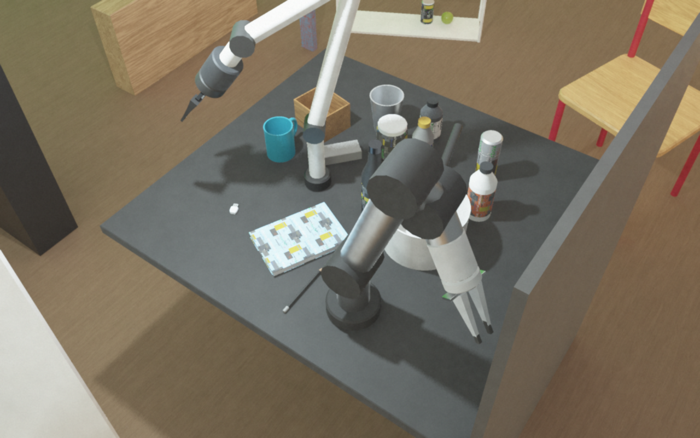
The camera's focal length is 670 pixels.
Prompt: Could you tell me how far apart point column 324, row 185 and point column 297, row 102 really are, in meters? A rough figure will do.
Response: Approximately 0.27 m

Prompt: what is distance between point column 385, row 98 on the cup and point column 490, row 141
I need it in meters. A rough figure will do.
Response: Approximately 0.35 m

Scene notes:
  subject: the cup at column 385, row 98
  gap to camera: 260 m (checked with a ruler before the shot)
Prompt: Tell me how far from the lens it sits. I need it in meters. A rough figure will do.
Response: Roughly 1.82 m. The 260 m figure must have the wrong number or unit.

